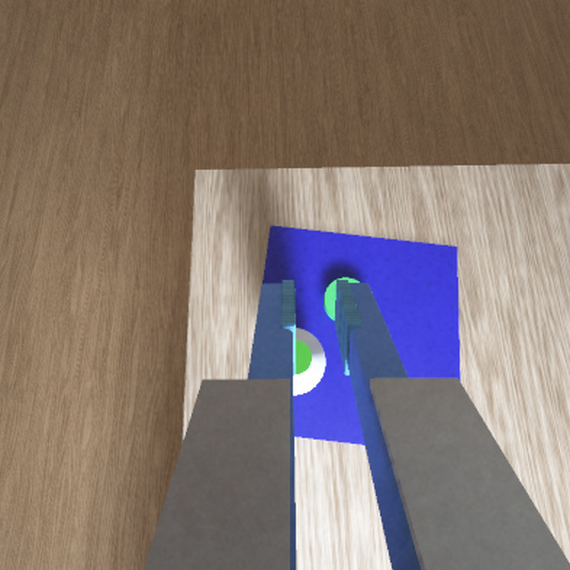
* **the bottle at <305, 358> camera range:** 0.34 m.
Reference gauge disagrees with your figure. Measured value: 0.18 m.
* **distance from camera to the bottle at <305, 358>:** 0.18 m.
